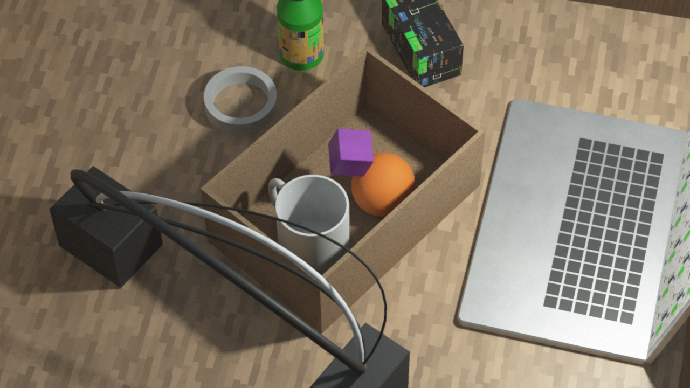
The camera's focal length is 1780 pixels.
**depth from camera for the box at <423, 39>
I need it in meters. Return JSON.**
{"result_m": 2.37}

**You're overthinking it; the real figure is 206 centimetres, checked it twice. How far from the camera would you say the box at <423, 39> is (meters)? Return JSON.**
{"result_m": 2.06}

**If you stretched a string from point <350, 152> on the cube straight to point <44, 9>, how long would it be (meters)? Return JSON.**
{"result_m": 0.48}

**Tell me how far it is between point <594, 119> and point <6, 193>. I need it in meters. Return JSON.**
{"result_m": 0.68}

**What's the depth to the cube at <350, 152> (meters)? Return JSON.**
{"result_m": 1.91}

